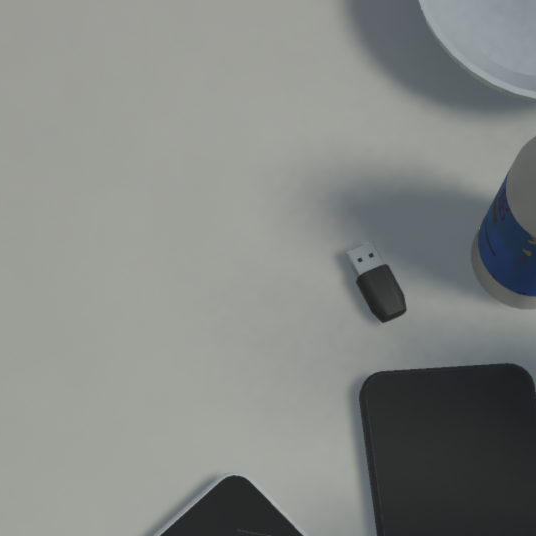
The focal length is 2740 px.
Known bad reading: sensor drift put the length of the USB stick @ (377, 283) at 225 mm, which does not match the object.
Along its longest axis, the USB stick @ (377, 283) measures 34 mm.
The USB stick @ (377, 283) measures 15 mm across.
